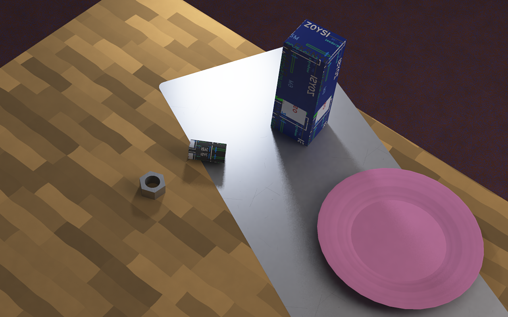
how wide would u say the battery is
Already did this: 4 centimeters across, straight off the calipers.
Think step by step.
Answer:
Actual span ≈ 4.0 cm (as stated)
No estimate is needed, so the answer is 4.0 cm.
